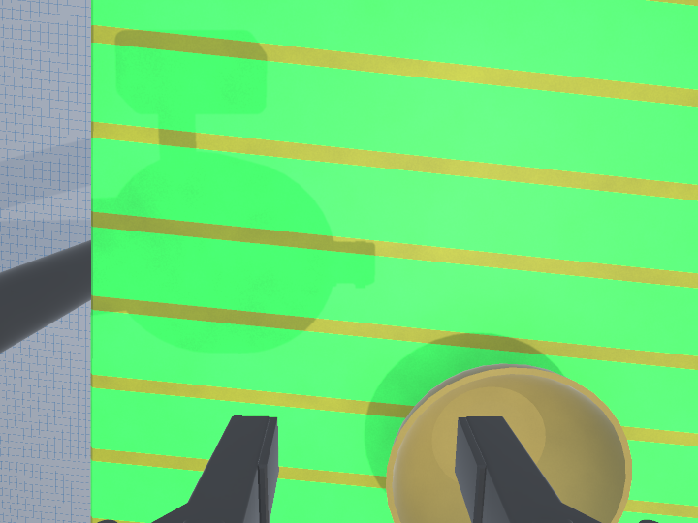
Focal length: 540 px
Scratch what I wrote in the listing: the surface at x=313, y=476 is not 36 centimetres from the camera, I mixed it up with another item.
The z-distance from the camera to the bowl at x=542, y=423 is 28.2 centimetres.
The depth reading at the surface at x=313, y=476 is 29.4 centimetres.
